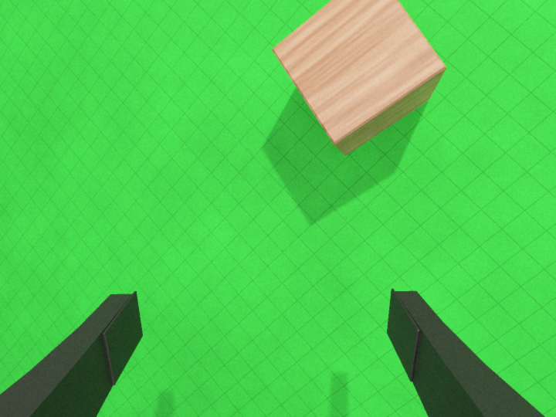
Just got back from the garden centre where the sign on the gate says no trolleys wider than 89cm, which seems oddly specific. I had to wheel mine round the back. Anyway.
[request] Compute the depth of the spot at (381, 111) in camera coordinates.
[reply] Looks like 12cm.
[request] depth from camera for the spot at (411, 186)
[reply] 16cm or so.
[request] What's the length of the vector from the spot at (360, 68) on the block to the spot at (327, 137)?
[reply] Straight line: 5cm.
